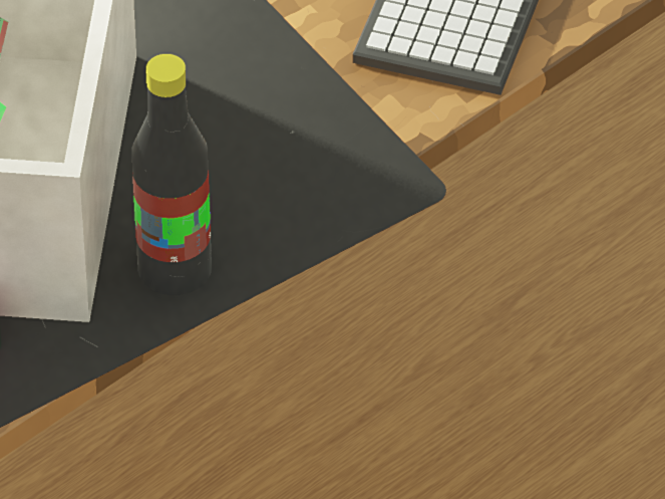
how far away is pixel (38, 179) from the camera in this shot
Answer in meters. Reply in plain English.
It's 3.58m away.
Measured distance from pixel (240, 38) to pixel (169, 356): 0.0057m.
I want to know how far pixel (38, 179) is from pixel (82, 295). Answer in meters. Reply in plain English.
0.14m
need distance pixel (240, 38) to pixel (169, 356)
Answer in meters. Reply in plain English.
Roughly 0.91m. The 0.0057m figure must have the wrong number or unit.
